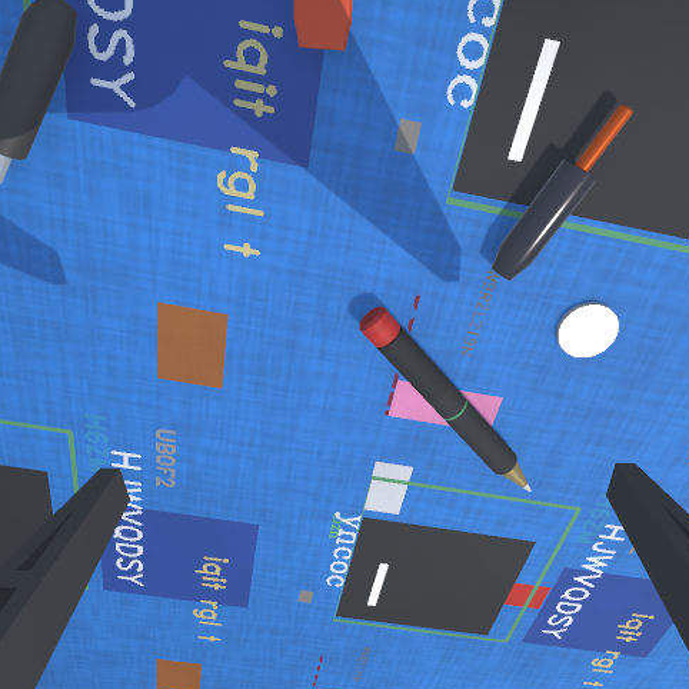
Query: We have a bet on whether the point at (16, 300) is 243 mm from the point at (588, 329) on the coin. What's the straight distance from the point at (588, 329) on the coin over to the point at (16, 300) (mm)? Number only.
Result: 185
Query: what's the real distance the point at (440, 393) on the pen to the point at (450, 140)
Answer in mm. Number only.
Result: 77
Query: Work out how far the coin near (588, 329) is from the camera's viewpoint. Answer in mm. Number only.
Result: 157
